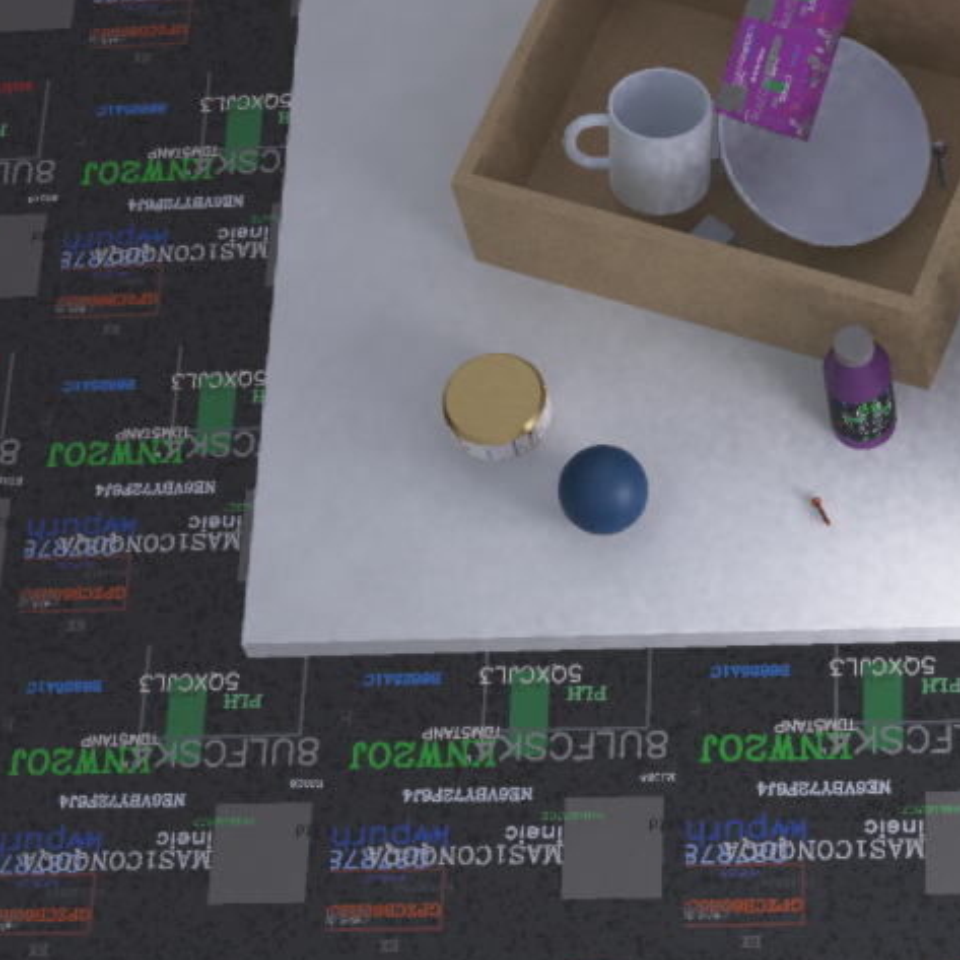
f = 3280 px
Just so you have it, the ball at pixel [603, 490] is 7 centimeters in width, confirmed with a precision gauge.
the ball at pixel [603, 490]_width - 7 centimeters
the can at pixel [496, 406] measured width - 8 centimeters
